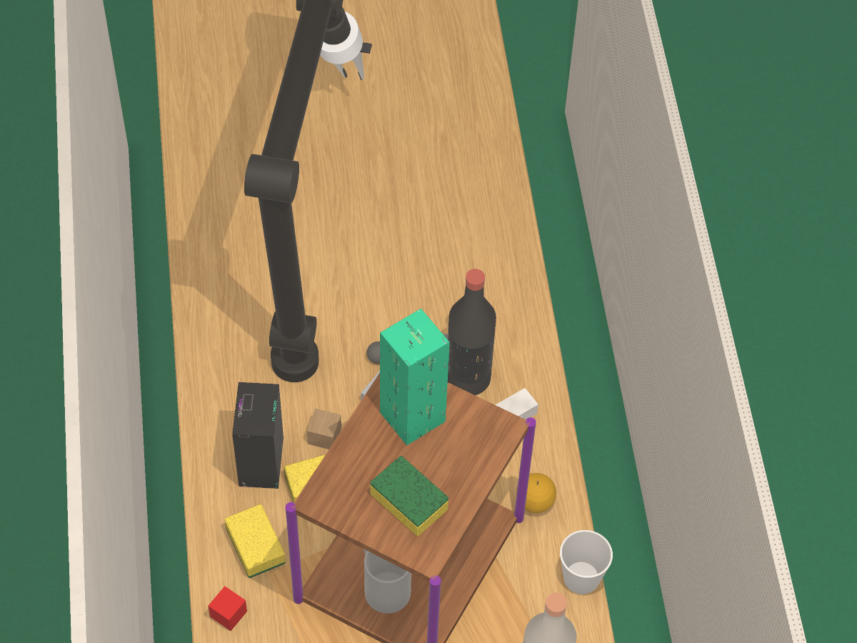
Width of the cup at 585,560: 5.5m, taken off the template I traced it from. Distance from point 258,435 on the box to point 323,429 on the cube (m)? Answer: 0.18m.
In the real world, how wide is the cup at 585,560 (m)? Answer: Roughly 0.08m. The 5.5m figure must have the wrong number or unit.
